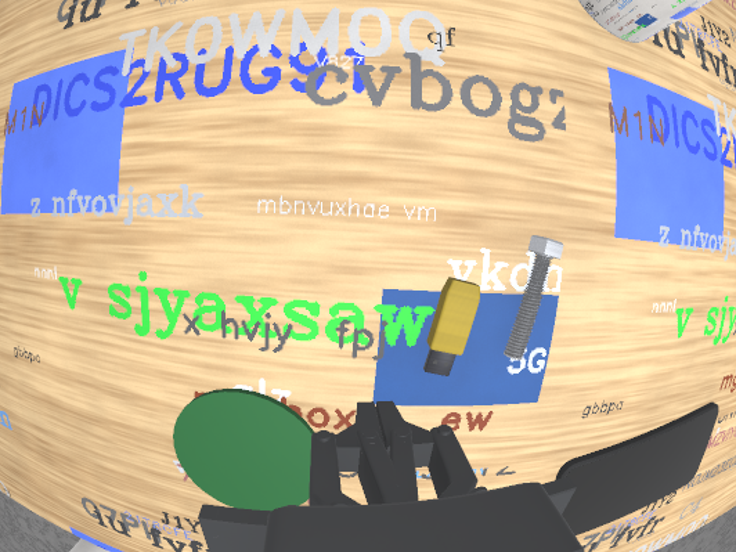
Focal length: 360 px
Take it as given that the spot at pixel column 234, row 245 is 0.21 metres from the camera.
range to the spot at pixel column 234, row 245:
0.21 metres
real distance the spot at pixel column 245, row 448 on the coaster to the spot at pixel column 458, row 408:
0.15 metres
